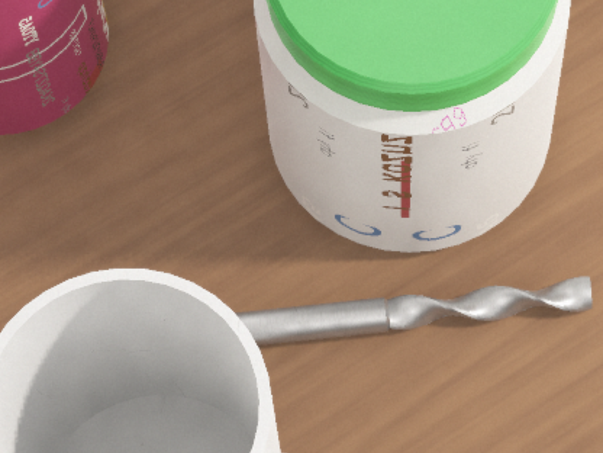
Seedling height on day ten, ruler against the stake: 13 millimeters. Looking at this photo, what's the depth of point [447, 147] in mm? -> 631
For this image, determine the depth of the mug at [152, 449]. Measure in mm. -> 684
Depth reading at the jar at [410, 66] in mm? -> 606
